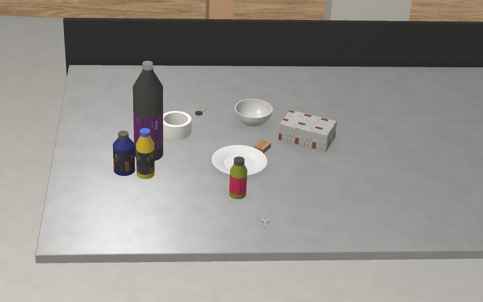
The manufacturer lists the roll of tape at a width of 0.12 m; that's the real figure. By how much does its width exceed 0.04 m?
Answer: 0.08 m
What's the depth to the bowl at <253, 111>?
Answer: 4.31 m
